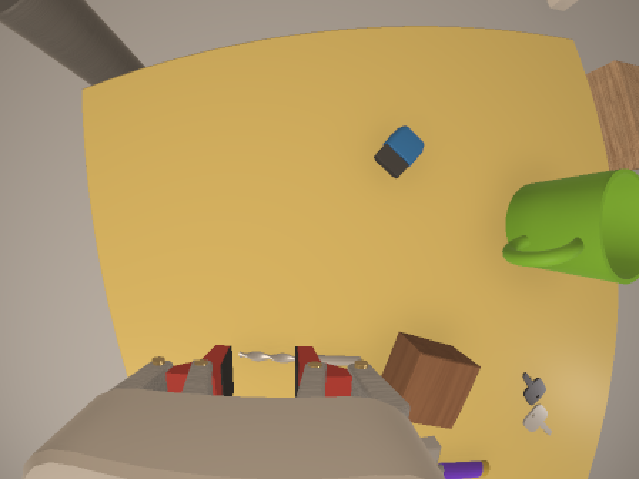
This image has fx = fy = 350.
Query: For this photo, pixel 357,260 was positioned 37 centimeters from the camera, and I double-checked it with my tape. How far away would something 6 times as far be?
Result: 222 centimeters
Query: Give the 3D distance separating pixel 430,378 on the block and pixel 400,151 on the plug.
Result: 22.6 centimeters
